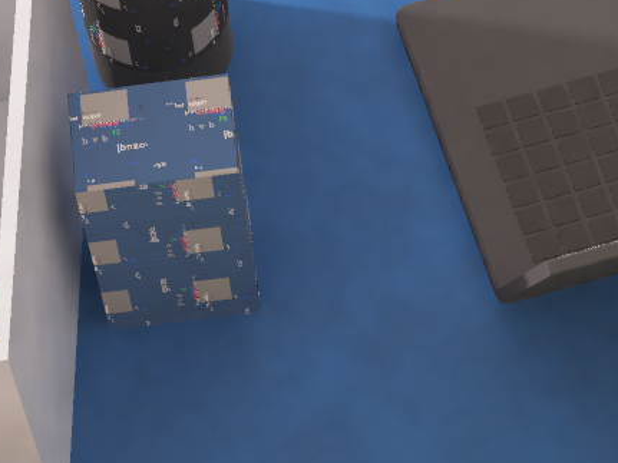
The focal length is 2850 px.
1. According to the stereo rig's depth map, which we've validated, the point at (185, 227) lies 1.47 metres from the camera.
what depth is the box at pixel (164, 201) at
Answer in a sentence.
The distance between the lens and the box at pixel (164, 201) is 1.45 metres.
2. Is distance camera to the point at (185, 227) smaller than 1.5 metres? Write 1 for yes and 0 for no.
1
